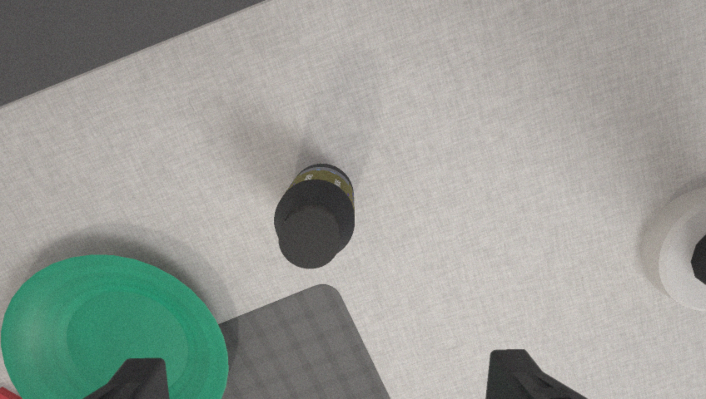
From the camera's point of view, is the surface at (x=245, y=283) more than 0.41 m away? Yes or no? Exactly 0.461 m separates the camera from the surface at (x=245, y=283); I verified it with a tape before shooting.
Yes
